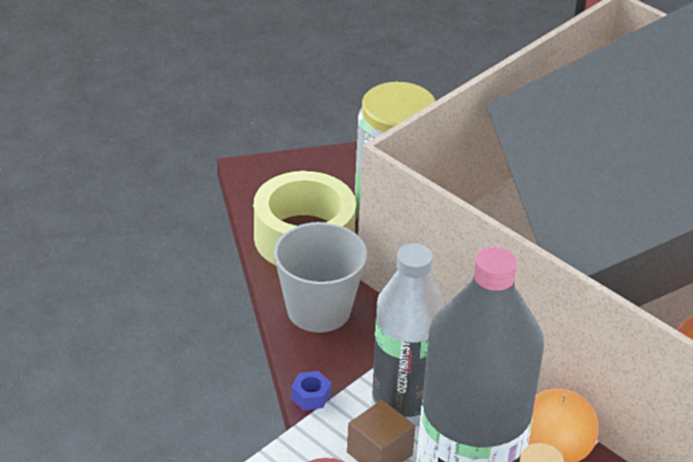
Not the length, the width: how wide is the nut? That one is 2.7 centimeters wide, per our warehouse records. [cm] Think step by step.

Actual size = 2.7 cm, as given
Answer: 2.7 cm
